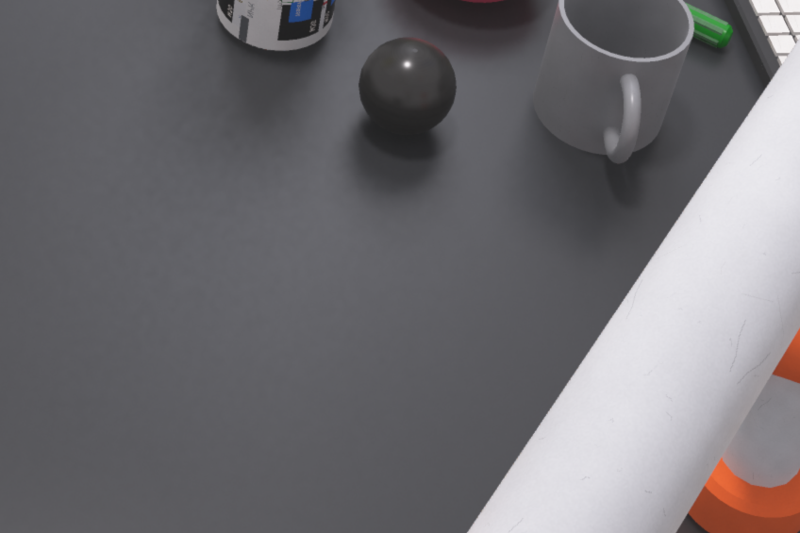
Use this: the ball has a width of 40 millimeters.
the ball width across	40 millimeters
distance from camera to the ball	780 millimeters
